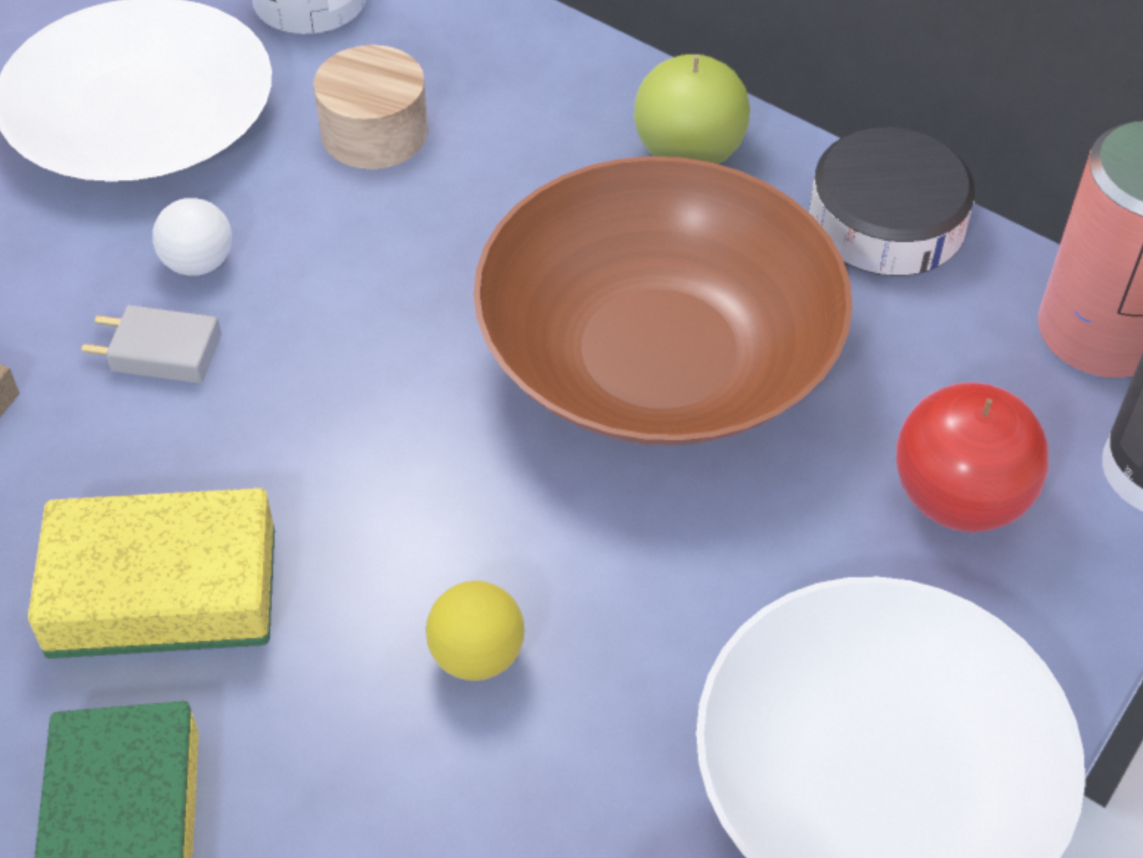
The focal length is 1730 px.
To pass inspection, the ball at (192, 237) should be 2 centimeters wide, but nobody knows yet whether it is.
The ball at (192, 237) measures 4 centimeters across.
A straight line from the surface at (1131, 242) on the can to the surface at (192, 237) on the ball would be 46 centimeters long.
